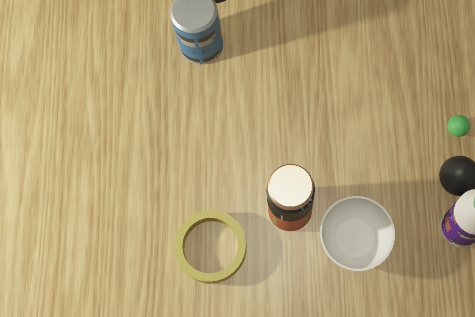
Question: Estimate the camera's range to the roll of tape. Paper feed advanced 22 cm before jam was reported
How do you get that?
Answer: Actual span ≈ 9.7 cm
Edge pixels: (185, 272), (236, 221)
Span in the image = √((236 - 185)² + (272 - 221)²) = 72 px
Focal length ≈ 800 px
Depth = focal length × actual span / span in the image = 800 × 9.7 / 72 = 107.8 cm
